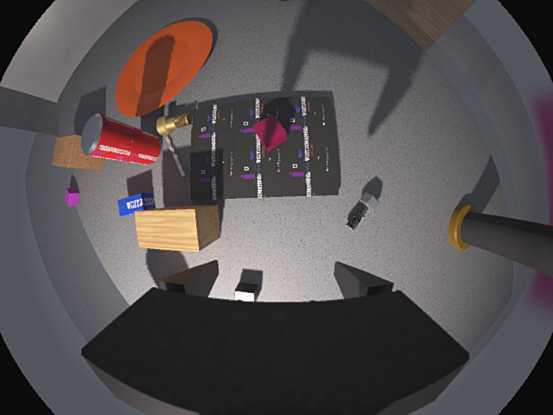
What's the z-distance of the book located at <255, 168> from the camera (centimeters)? 24.5 cm
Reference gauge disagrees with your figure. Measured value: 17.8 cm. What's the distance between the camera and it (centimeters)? 17.8 cm
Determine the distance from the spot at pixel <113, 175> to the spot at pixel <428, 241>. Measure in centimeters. 43.7 cm
